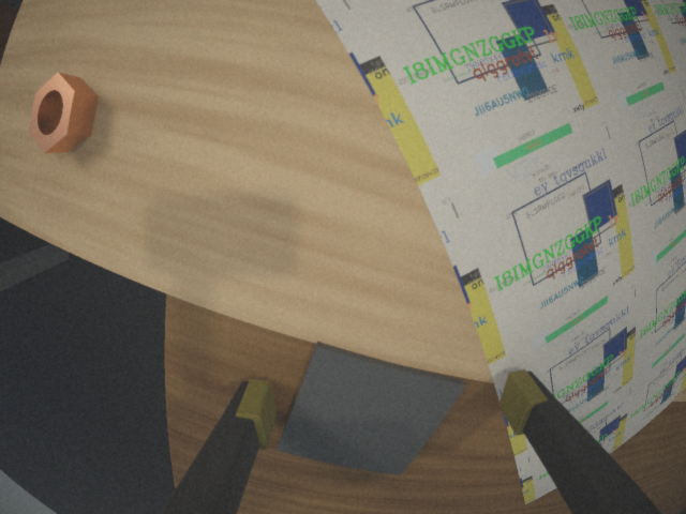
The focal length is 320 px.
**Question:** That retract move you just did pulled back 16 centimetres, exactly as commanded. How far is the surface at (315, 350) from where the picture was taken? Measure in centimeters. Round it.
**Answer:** 10 centimetres

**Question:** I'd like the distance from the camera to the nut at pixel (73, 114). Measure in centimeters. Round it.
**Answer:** 7 centimetres

